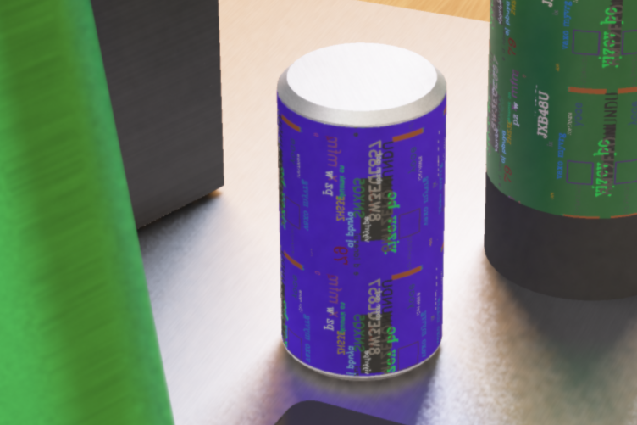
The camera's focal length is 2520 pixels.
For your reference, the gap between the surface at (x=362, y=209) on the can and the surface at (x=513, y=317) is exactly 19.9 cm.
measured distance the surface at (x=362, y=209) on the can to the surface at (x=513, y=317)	19.9 cm
